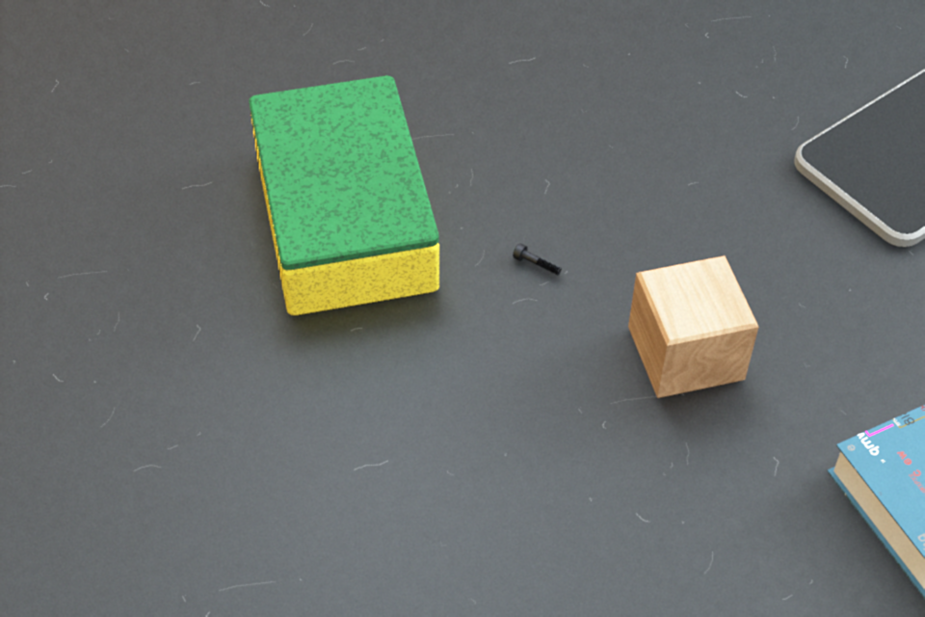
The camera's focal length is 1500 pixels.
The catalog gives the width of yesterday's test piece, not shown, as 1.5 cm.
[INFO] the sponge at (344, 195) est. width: 7 cm
